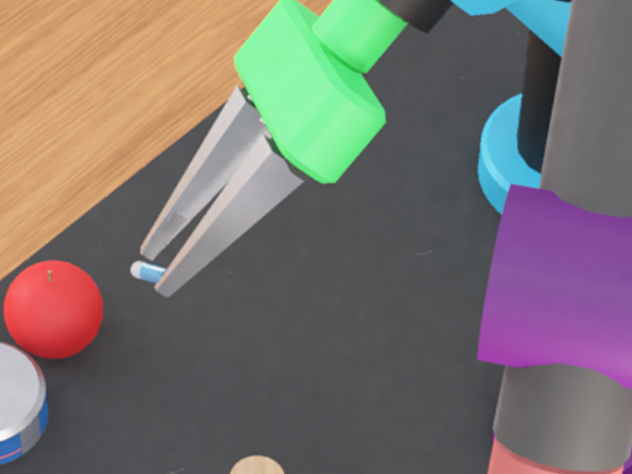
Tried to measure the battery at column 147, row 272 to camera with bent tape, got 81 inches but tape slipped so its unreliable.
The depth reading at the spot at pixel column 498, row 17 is 75 inches.
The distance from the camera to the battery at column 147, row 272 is 61 inches.
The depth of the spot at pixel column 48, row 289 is 65 inches.
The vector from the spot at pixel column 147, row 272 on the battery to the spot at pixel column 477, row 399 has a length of 10 inches.
